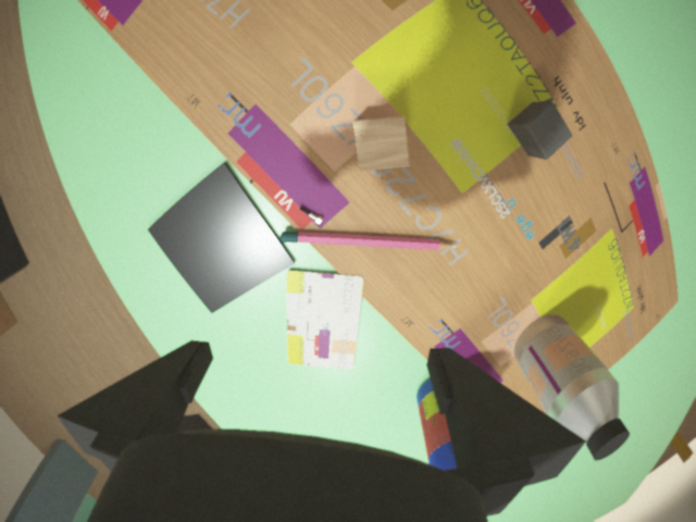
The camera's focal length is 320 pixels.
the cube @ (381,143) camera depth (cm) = 16
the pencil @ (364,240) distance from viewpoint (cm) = 20
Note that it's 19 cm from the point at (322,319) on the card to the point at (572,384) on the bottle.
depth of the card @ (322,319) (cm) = 24
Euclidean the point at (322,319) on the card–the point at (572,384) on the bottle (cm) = 19
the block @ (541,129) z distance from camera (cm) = 15
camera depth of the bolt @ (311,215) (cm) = 20
